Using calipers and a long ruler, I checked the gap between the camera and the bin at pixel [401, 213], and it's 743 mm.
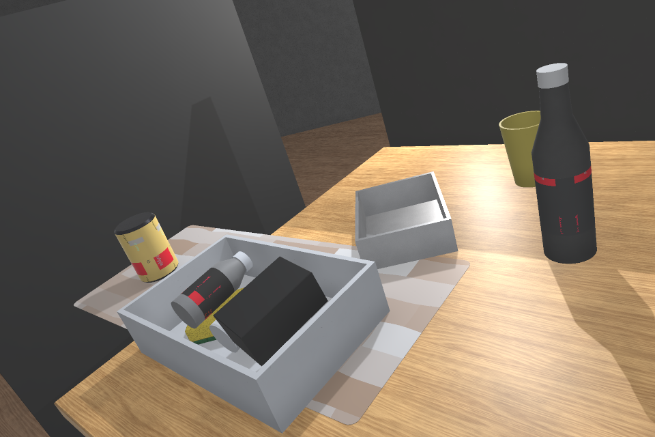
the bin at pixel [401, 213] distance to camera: 743 mm.
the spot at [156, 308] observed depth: 629 mm.
